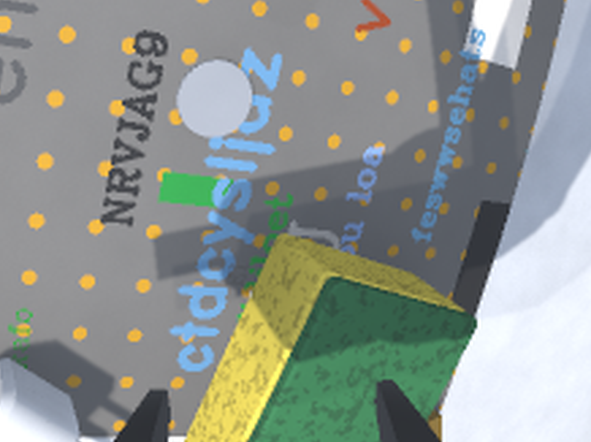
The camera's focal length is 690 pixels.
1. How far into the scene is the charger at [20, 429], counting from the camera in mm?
roughly 175 mm
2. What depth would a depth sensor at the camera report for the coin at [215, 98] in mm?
roughly 198 mm
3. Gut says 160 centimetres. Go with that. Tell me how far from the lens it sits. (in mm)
roughly 198 mm
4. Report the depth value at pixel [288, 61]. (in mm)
roughly 206 mm
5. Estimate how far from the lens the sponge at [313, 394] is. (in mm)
roughly 202 mm
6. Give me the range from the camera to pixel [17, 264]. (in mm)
roughly 191 mm
